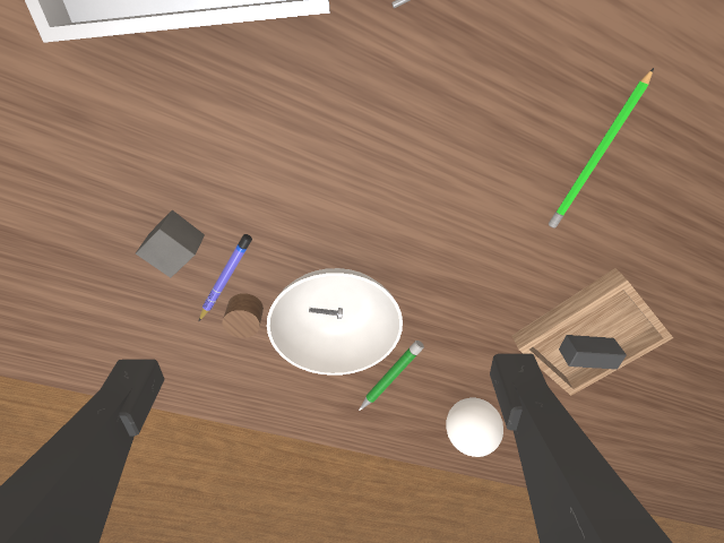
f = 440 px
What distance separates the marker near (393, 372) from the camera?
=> 19.7 inches
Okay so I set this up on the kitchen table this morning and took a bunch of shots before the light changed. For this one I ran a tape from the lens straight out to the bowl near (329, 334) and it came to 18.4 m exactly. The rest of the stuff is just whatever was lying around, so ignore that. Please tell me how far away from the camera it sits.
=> I think there's been a mix-up: it looks like 18.4 inches, not 18.4 m.
